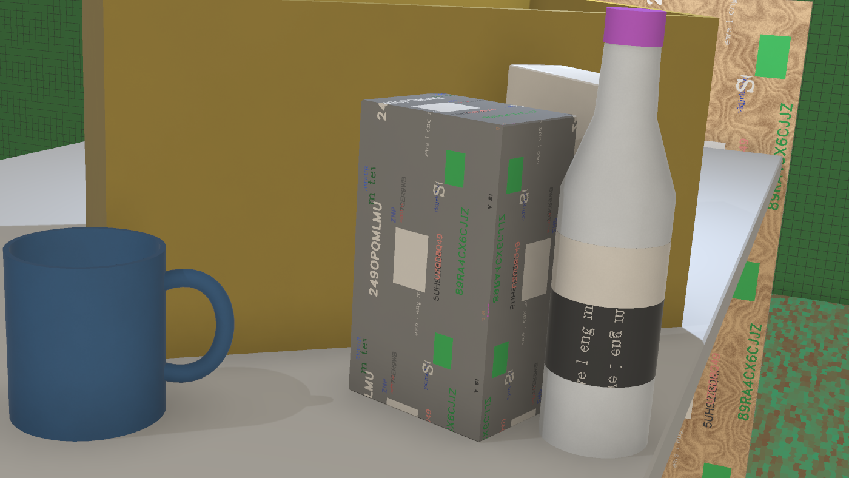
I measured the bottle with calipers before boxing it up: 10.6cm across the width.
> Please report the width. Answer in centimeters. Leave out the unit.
10.6
